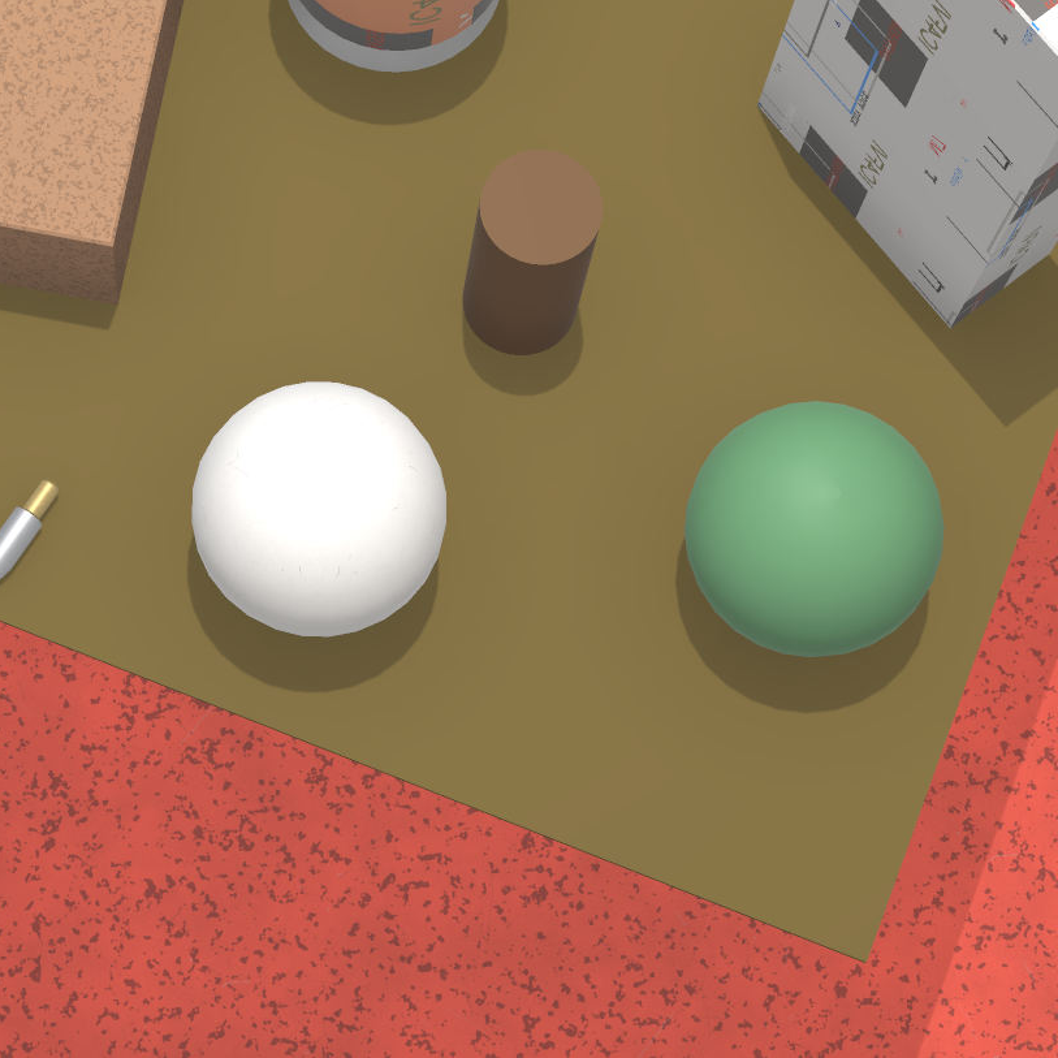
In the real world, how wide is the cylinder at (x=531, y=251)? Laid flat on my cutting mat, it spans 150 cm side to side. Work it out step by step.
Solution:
150 cm can't be right, so I'll go by the picture.
Distance ≈ 95.5 cm
Opposite edges: (473, 237), (587, 266)
Apparent span = √((587 - 473)² + (266 - 237)²) = 118 px
Focal length ≈ 3700 px
Physical span = distance × apparent span / focal length = 95.5 × 118 / 3700 = 3.0 cm
